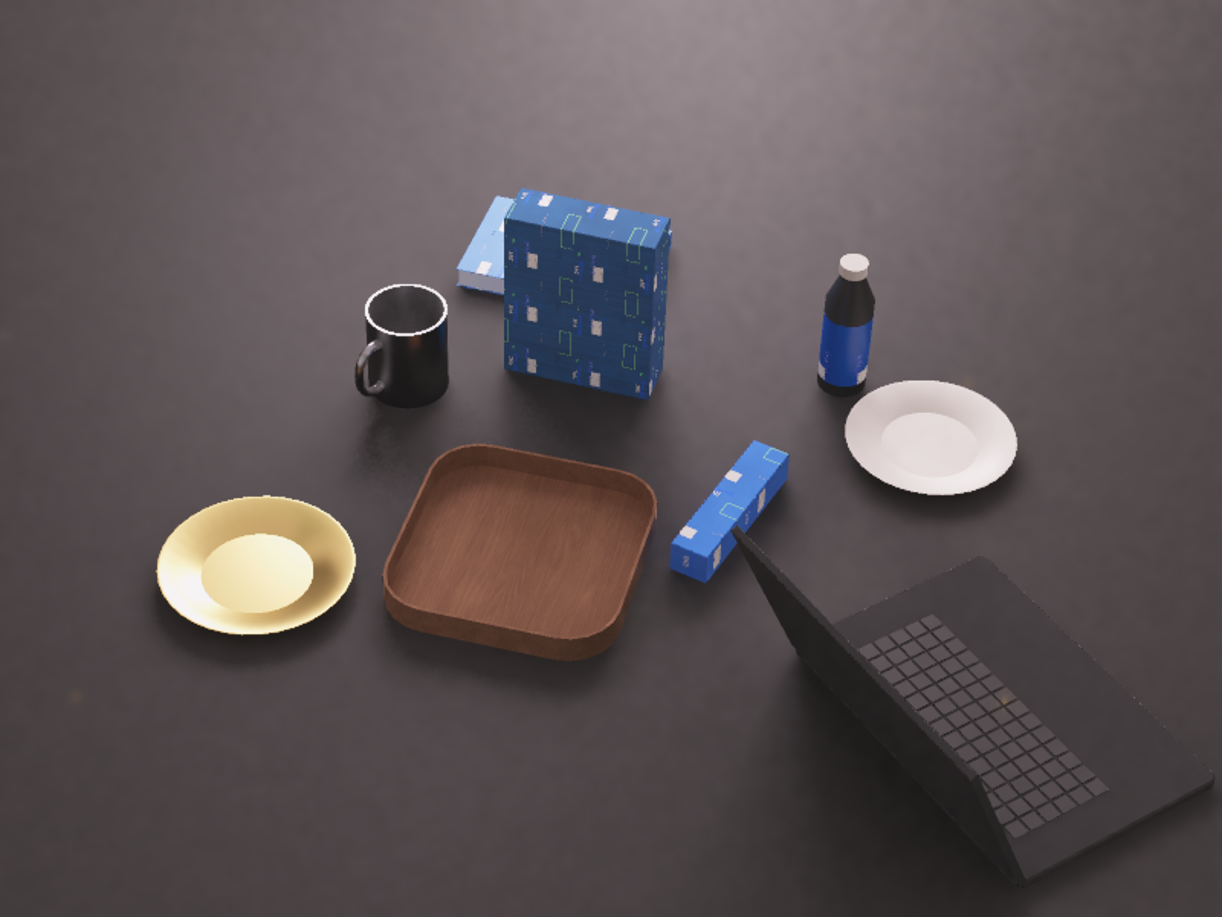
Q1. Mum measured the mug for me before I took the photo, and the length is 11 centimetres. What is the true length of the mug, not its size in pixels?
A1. 11 centimetres

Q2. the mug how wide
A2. 7 centimetres

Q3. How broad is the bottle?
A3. 4 centimetres

